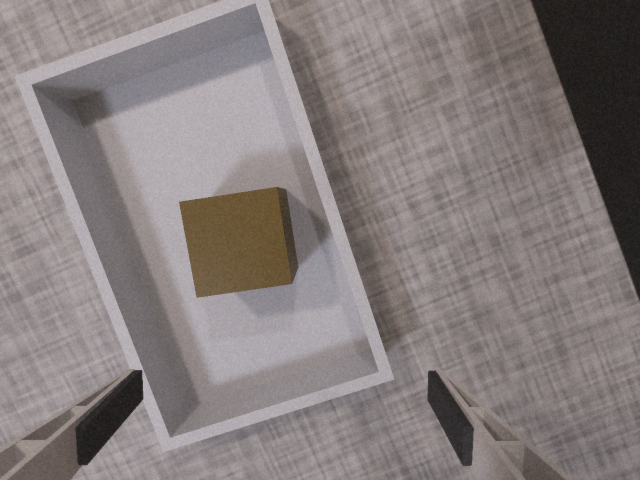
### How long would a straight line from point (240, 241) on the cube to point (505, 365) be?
About 209 millimetres

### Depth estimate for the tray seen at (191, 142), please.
About 277 millimetres

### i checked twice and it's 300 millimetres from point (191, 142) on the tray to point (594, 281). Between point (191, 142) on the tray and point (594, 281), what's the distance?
300 millimetres

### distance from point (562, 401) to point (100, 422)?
About 313 millimetres

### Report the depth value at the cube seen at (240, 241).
About 232 millimetres

